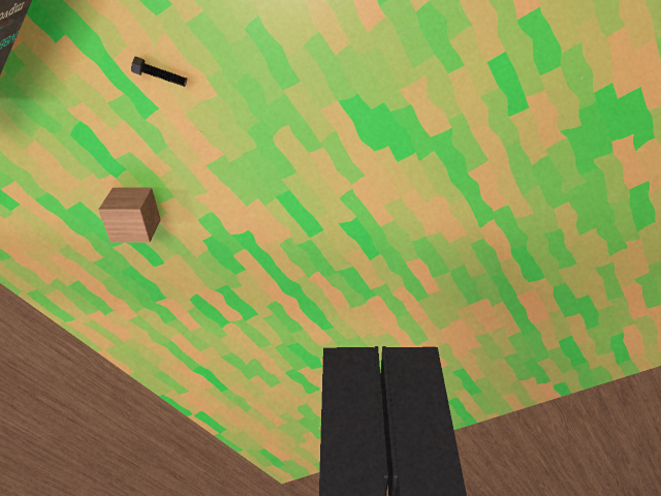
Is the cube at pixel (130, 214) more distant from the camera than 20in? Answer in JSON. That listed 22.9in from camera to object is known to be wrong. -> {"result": false}
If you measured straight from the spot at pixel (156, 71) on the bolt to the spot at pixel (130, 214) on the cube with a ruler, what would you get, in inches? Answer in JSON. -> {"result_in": 3.8}
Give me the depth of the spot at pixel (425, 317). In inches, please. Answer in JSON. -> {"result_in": 17.4}
